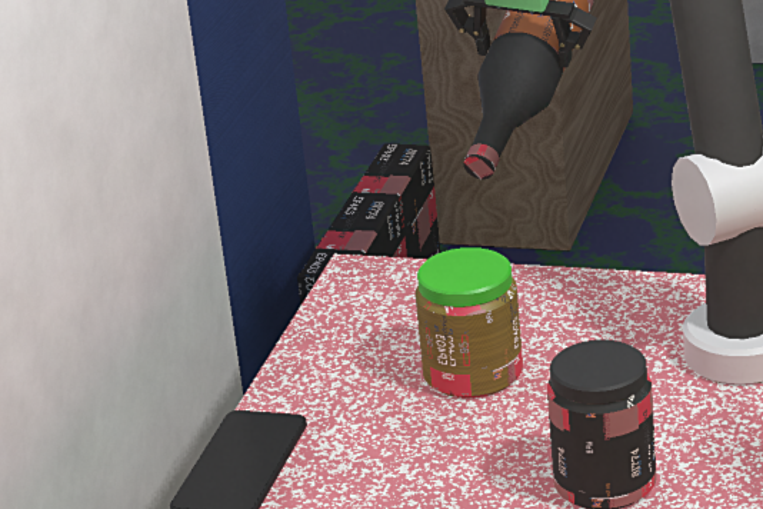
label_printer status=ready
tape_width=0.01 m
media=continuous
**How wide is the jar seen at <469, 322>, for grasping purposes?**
0.08 m

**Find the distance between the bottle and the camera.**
2.23 m

